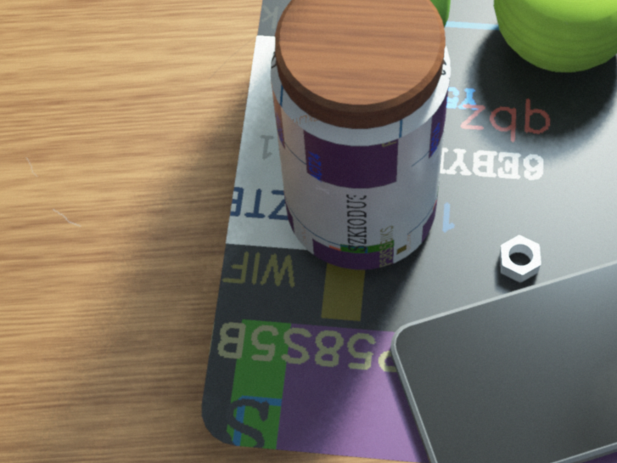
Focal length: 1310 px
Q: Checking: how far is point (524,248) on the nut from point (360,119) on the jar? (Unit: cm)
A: About 13.8 centimetres, straight-line.
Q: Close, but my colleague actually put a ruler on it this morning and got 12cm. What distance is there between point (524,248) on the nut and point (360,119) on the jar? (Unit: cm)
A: Straight line: 12 centimetres.
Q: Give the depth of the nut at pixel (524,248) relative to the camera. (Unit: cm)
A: It's 48.9 centimetres away.
